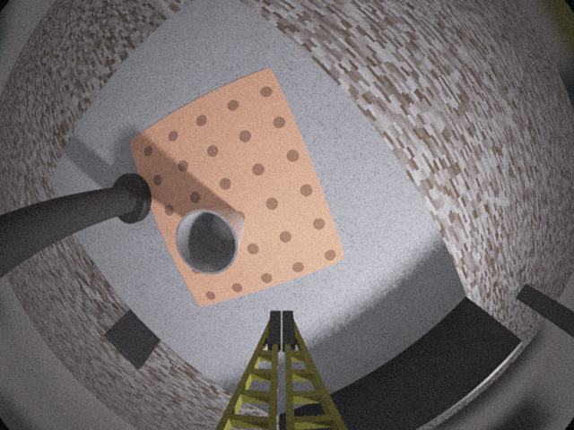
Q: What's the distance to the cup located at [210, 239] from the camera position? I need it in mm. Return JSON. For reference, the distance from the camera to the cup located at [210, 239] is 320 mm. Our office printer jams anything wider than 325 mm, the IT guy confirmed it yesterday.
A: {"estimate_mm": 320}
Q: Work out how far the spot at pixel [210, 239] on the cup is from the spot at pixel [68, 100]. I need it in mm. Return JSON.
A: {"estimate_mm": 2115}
